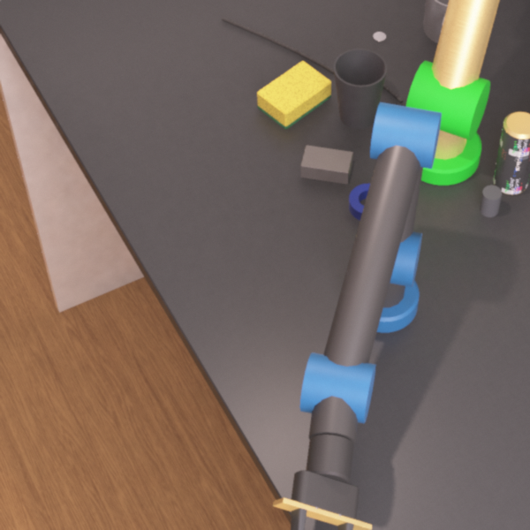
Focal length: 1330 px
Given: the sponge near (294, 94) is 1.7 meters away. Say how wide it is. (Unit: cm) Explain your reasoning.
Depth = 170.0 cm (given)
Endpoints: (281, 76), (307, 113)
Size in the image = √((307 - 281)² + (113 - 76)²) = 45 px
Physical size = depth · size in the image / focal length = 170.0 · 45 / 1330 = 5.8 cm
